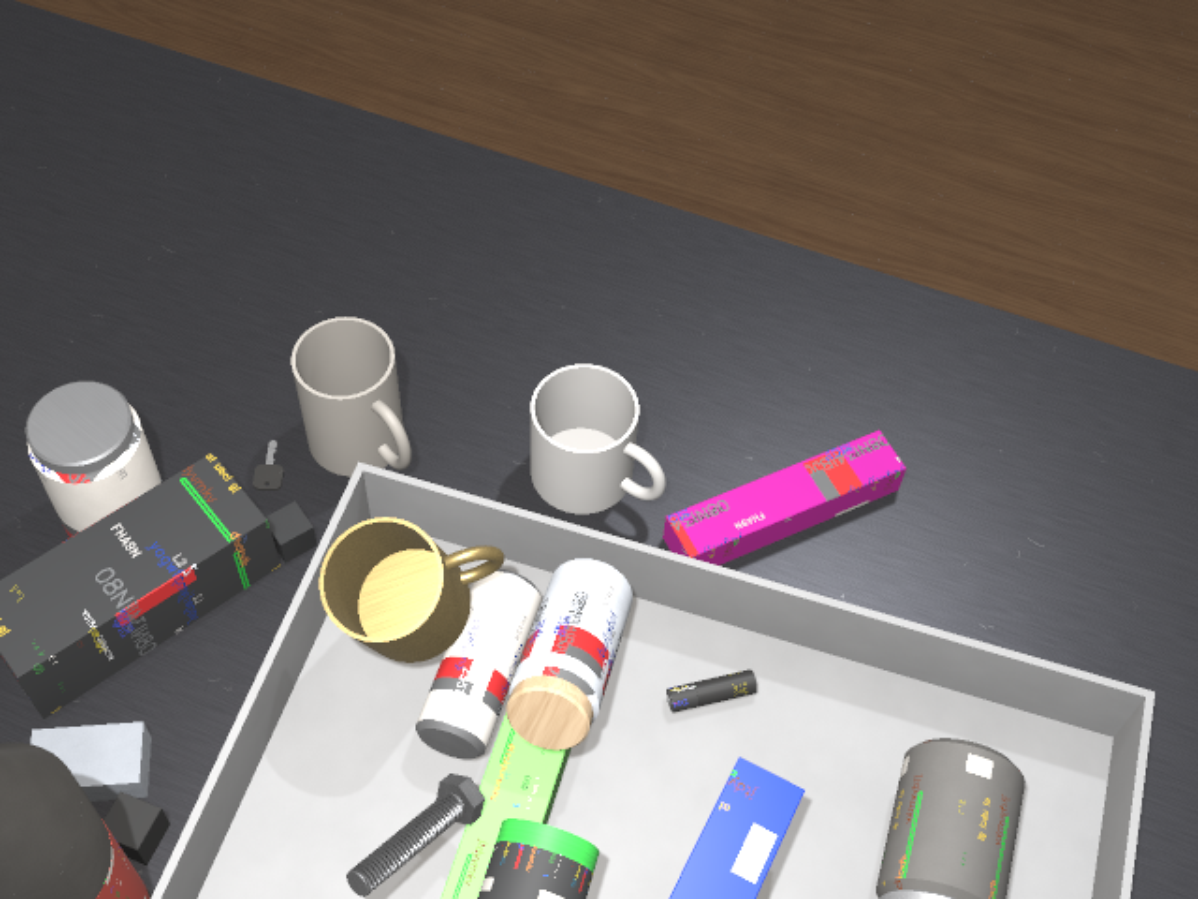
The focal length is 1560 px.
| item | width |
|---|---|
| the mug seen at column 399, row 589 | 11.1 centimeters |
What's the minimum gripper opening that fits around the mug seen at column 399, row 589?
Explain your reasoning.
True span ≈ 11.1 cm (as stated)
Answer: 11.1 cm
